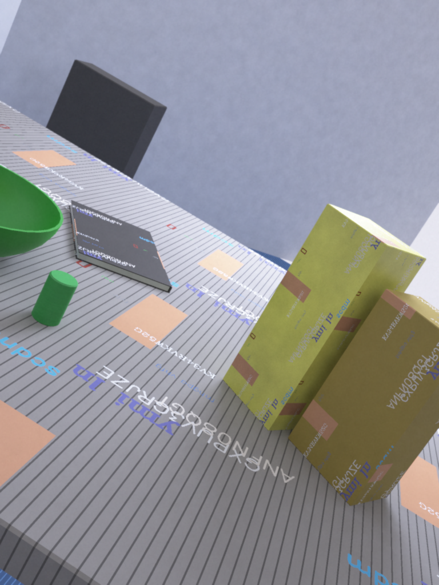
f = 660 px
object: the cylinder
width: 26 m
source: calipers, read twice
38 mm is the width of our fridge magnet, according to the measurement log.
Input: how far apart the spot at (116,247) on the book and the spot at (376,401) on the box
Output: 396 mm
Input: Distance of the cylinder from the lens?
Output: 569 mm
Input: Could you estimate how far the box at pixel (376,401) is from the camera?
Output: 560 mm
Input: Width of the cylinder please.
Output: About 26 mm, going by the photo. Is 26 m a typo?
